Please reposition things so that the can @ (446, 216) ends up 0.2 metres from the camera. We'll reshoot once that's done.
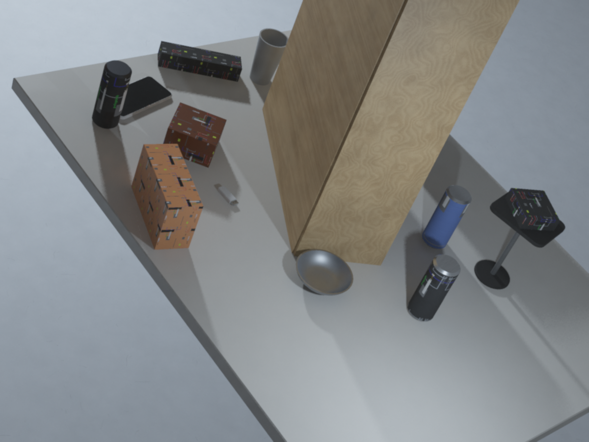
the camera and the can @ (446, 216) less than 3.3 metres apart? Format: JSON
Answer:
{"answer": true}
